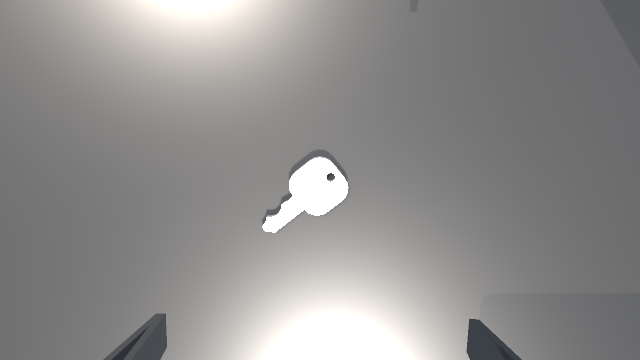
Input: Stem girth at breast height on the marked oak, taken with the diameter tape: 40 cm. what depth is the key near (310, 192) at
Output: About 22.7 cm from the camera.
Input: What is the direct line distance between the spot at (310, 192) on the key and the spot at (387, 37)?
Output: It's about 7.5 cm.
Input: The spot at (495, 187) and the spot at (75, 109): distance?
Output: Close to 19 cm.
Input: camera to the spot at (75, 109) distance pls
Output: It's about 22.2 cm away.
